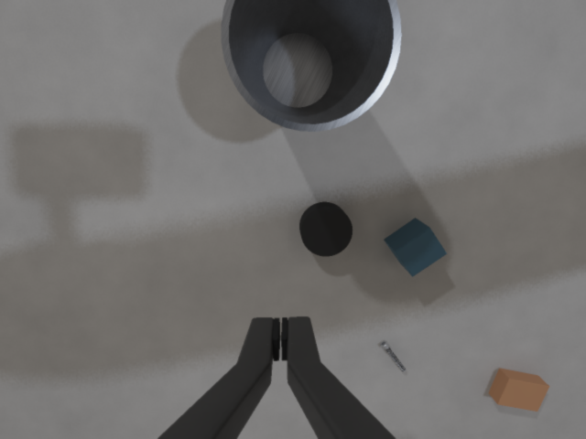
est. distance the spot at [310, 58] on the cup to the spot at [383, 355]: 23 centimetres
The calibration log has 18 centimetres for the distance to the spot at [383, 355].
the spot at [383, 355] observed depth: 18 centimetres
